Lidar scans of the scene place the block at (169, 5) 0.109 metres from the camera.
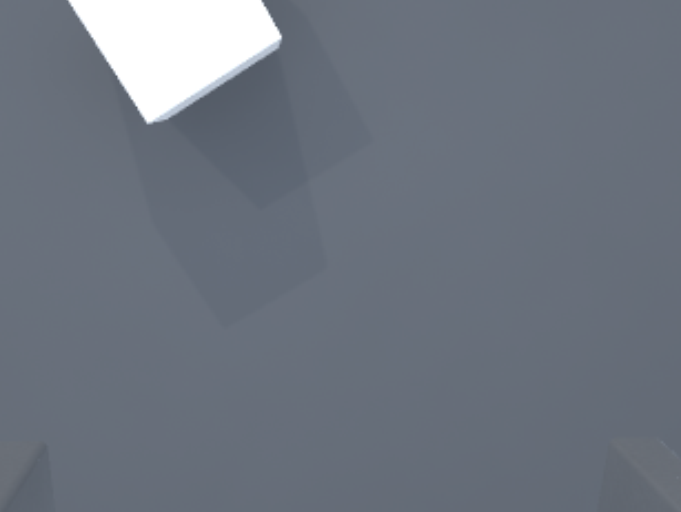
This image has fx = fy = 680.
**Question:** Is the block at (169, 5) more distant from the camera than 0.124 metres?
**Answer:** no

